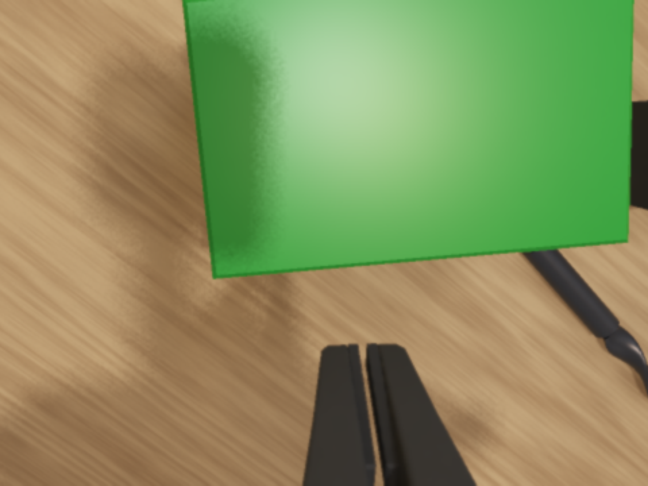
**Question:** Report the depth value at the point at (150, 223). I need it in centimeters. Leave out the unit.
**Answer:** 22.7

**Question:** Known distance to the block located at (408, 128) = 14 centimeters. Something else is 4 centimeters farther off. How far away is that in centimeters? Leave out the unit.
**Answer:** 18

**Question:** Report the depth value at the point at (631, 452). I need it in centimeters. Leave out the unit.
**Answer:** 25.2

